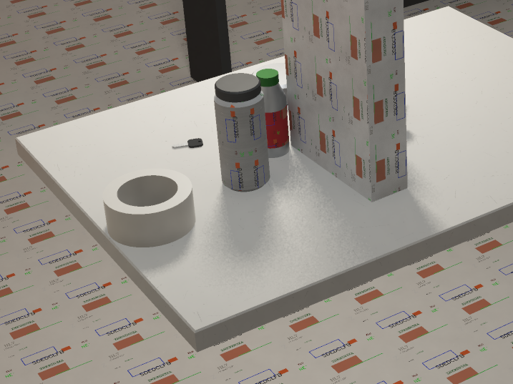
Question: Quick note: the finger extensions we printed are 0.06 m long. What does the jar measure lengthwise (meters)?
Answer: 0.16 m.

